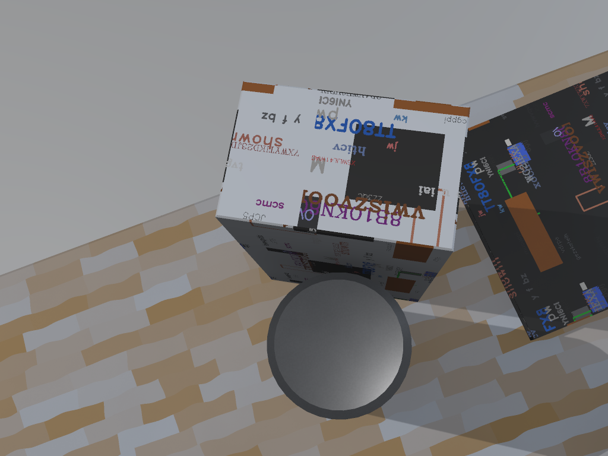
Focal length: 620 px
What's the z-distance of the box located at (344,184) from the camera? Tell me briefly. Roughly 252 millimetres.
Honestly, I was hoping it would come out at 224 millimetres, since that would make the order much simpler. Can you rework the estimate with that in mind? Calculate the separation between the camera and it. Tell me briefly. 252 millimetres from the camera.
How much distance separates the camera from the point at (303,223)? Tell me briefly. 250 millimetres.
